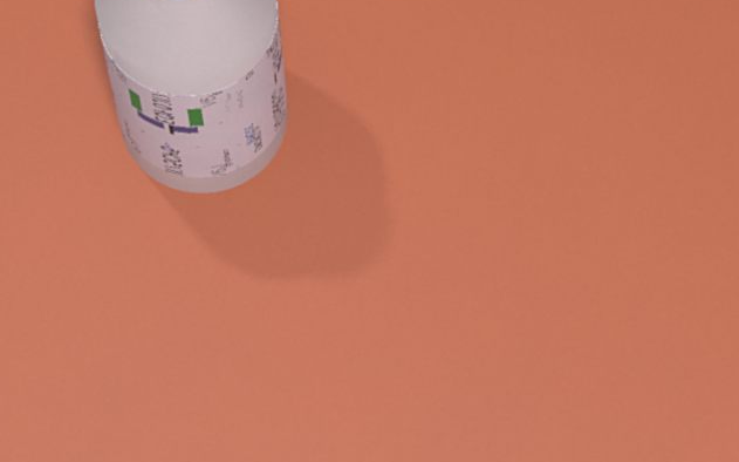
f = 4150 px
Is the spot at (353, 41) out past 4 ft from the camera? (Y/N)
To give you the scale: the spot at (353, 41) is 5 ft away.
Y
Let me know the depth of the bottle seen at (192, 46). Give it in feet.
5 ft
